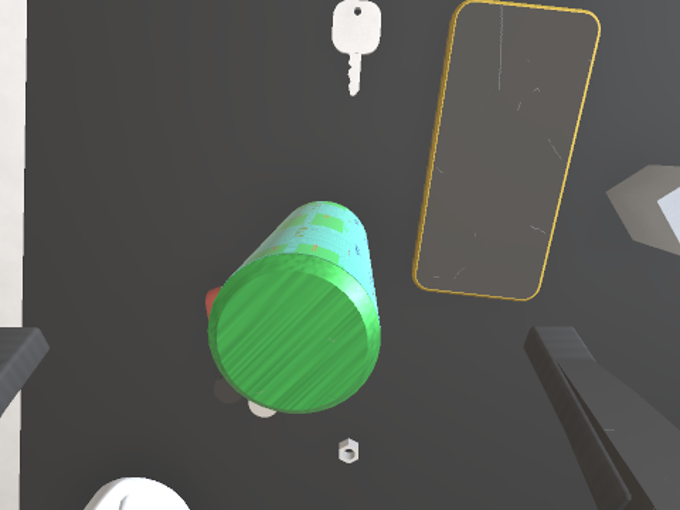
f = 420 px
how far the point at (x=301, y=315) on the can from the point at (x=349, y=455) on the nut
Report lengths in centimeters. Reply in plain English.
20.4 centimetres or so.
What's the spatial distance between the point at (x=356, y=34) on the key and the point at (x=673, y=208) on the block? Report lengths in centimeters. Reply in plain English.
~17.9 centimetres
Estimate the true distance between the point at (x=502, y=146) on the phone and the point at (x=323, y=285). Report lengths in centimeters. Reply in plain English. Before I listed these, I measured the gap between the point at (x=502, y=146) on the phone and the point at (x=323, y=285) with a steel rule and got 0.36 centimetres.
0.36 centimetres can't be right. It looks like about 15.9 centimetres.
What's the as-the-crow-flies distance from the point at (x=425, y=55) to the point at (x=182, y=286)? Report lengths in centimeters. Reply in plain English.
Just about 19.7 centimetres.
